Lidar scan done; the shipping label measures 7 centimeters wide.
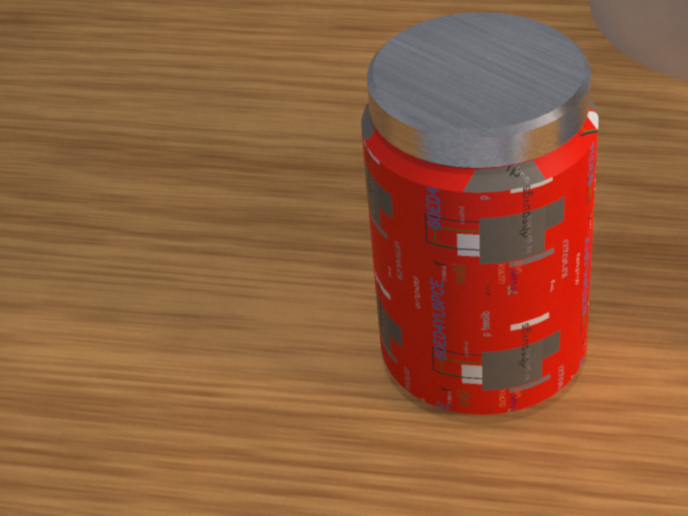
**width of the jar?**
7.3 centimeters

